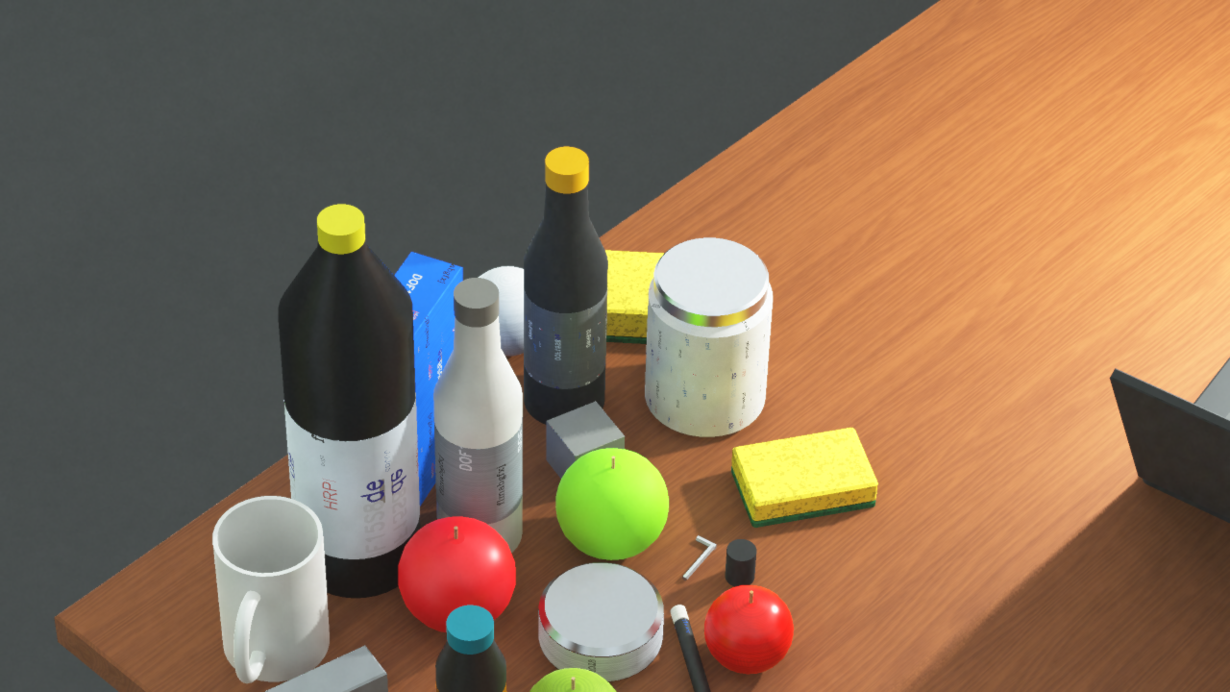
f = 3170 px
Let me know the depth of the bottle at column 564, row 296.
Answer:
Seen from the camera, the bottle at column 564, row 296 lies at a depth of 7.3 feet.
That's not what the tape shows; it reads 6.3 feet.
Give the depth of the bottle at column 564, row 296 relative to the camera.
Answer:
The camera sees the bottle at column 564, row 296 at a depth of 6.3 feet.
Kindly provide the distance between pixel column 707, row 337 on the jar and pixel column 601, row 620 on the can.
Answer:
The Euclidean distance from pixel column 707, row 337 on the jar to pixel column 601, row 620 on the can measures 0.6 feet.
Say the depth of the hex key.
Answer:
Seen from the camera, the hex key lies at a depth of 6.3 feet.
